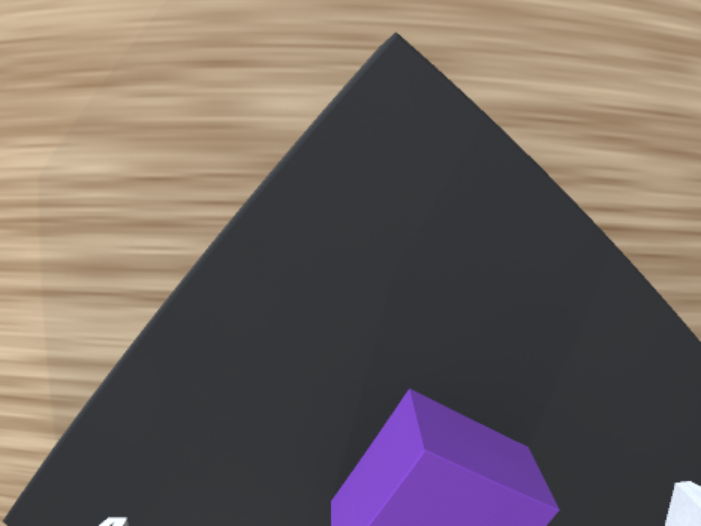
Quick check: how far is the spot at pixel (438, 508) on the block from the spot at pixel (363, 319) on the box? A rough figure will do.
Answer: Around 2 inches.
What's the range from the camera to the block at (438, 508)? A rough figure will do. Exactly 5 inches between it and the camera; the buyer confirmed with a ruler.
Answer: 5 inches.
